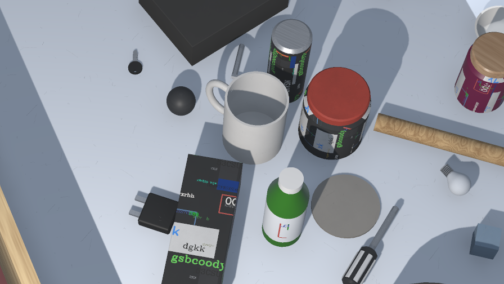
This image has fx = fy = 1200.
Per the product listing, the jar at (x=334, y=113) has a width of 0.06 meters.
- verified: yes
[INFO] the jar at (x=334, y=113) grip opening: 0.06 meters
